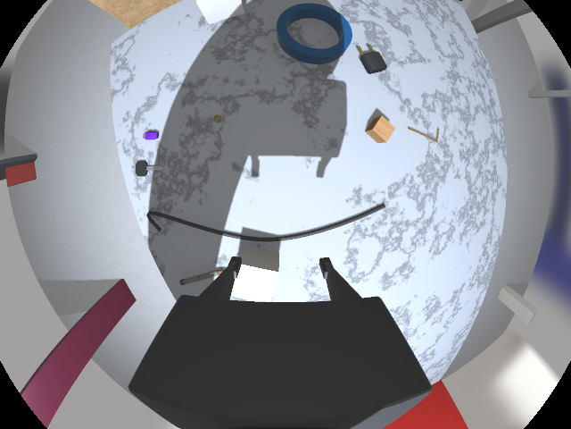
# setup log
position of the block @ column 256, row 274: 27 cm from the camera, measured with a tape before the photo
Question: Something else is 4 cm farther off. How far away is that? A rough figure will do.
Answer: 31 cm.

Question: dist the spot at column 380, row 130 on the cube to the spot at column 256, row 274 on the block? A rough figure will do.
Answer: 27 cm.

